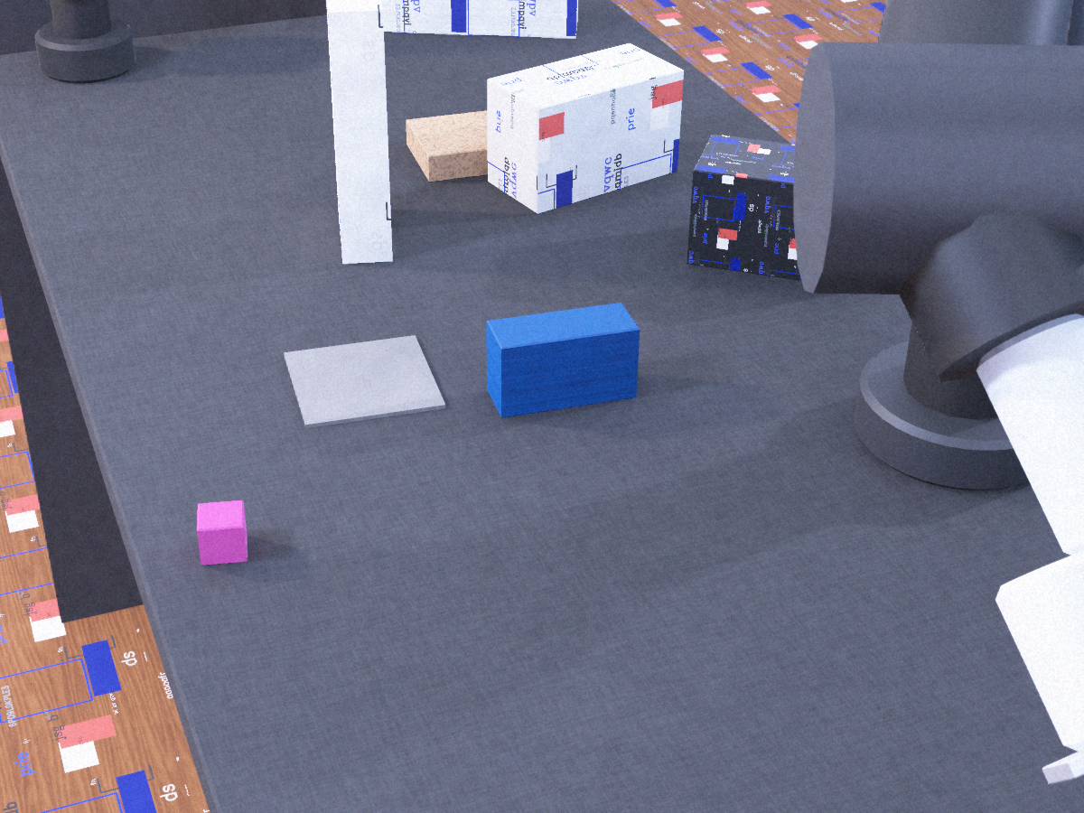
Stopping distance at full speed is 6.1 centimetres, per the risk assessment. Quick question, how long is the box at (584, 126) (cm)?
15.4 centimetres.

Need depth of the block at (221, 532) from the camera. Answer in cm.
89.1 centimetres.

